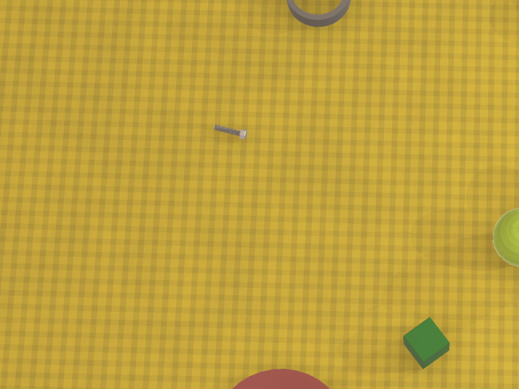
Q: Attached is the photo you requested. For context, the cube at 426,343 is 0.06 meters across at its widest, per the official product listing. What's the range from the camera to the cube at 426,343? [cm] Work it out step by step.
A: Physical span ≈ 6.0 cm (as stated)
Edge pixels: (411, 353), (441, 332)
Span in the image = √((441 - 411)² + (353 - 332)²) = 37 px
Focal length ≈ 1820 px
Distance from the camera = focal length × physical span / span in the image = 1820 × 6.0 / 37 = 295.1 cm
